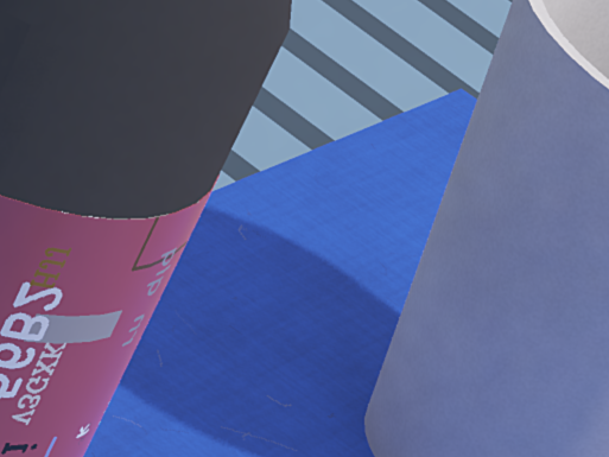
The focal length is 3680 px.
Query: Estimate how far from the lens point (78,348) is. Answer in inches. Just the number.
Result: 18.5
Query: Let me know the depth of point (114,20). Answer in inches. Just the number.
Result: 17.4
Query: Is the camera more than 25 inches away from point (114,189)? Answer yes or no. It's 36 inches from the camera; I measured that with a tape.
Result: yes
